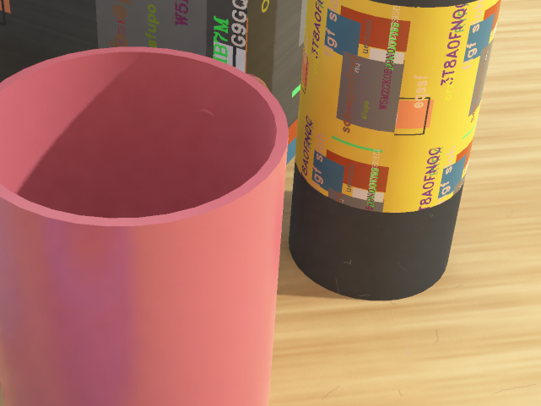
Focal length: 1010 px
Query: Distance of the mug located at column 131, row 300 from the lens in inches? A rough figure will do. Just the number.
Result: 9
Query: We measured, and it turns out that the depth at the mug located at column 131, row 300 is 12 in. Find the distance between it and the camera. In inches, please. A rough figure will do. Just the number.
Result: 12
